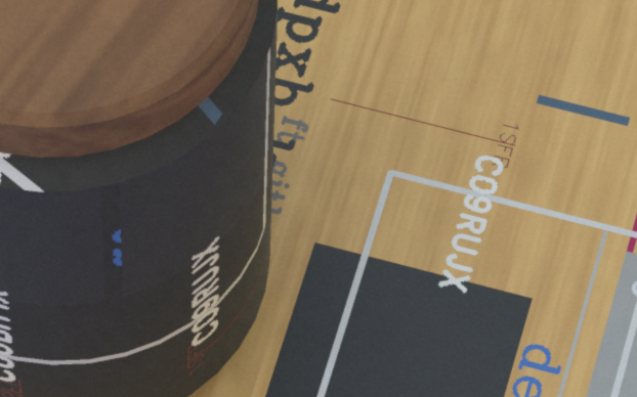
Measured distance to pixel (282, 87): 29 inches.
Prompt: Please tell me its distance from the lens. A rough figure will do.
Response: 29 inches

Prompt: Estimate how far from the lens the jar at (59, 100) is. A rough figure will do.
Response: 24 inches

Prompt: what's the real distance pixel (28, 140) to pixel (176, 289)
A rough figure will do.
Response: 2 inches

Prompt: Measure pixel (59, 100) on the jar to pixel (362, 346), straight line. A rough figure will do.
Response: 5 inches

